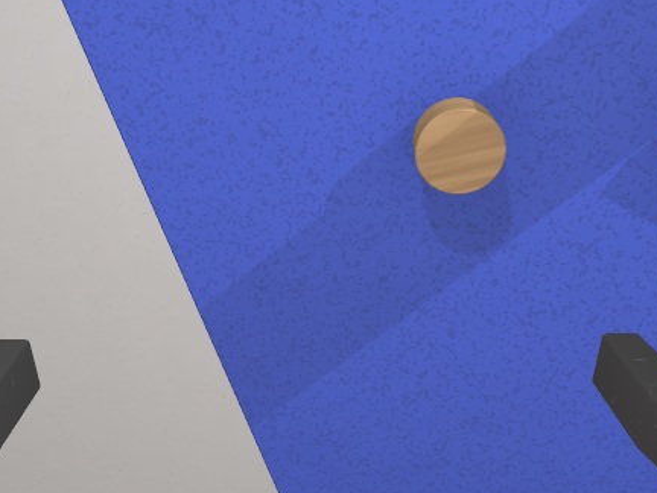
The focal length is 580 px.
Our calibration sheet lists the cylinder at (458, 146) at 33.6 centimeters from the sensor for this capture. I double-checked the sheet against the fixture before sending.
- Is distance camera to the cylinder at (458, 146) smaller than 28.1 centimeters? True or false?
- False.
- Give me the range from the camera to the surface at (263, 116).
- 37.1 centimeters.
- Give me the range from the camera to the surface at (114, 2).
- 34.7 centimeters.
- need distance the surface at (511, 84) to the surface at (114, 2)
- 24.8 centimeters.
